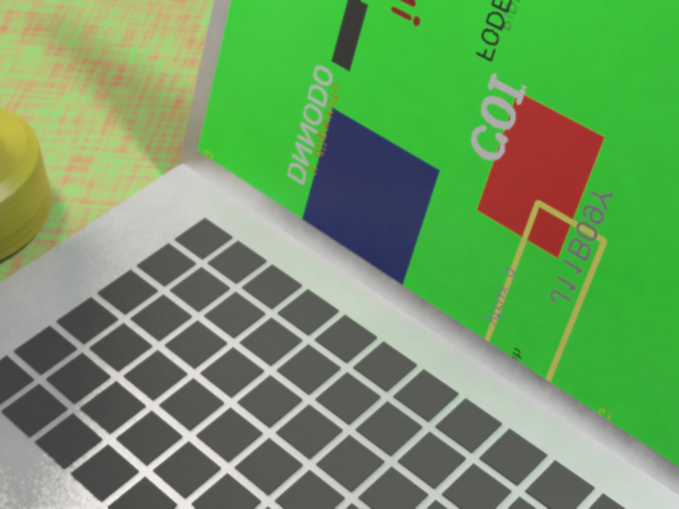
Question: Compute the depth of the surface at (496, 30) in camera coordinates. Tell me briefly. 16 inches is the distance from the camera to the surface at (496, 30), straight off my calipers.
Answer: The depth of the surface at (496, 30) is 16 inches.

